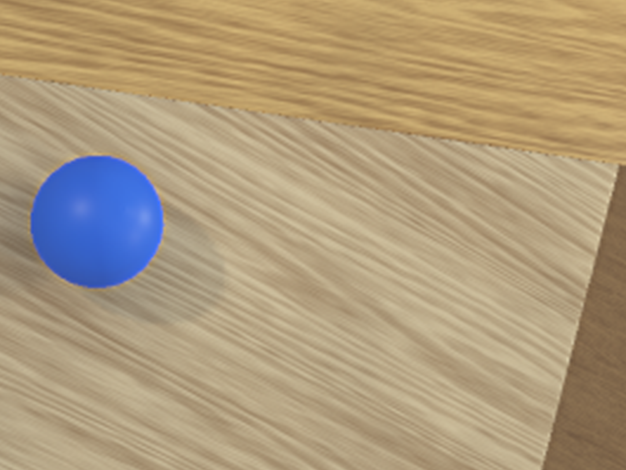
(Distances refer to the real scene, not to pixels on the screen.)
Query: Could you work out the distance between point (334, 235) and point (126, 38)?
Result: 10.6 centimetres.
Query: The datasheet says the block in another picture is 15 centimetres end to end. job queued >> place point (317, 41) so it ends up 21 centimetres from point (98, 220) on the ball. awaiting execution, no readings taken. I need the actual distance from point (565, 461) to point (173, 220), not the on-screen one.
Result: 129.5 centimetres.
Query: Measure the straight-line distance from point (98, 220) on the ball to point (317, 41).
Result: 14.1 centimetres.
